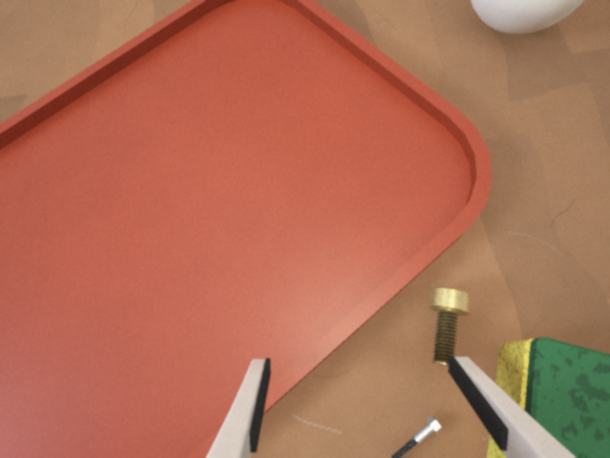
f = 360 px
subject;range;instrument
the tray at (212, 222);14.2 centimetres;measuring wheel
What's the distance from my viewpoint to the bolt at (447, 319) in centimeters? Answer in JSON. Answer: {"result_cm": 11.5}
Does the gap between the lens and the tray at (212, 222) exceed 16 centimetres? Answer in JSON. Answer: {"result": false}
